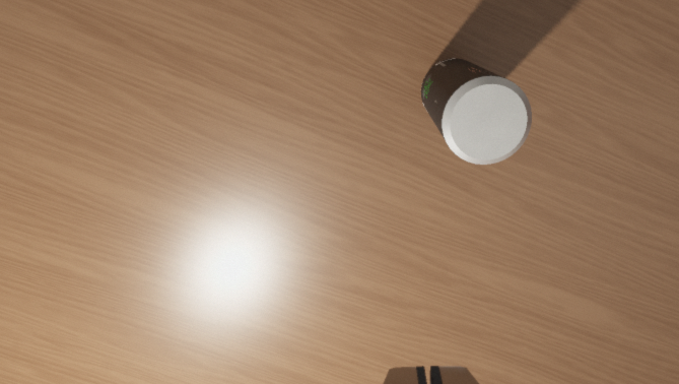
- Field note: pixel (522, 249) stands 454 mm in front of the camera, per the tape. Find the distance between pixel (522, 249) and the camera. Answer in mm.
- 454 mm
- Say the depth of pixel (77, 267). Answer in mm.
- 486 mm
